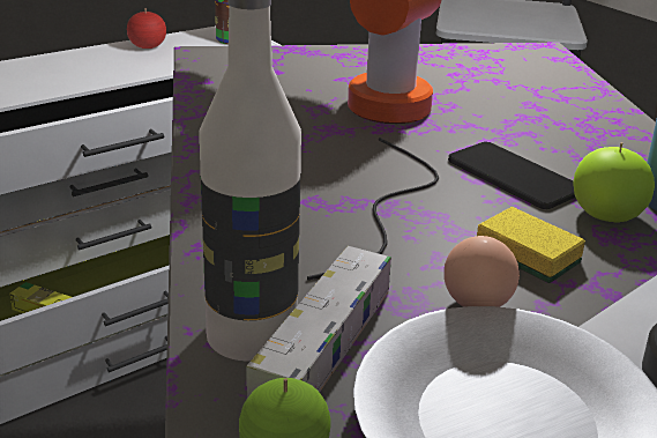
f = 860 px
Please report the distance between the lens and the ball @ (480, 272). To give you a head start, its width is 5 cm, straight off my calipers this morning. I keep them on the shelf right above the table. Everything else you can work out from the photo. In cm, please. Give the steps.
True size = 5.0 cm (as stated)
Opposite edges: (443, 271), (517, 271)
Apparent size = 517 - 443 = 74 px
Distance = focal length × true size / apparent size = 860 × 5.0 / 74 = 58.1 cm
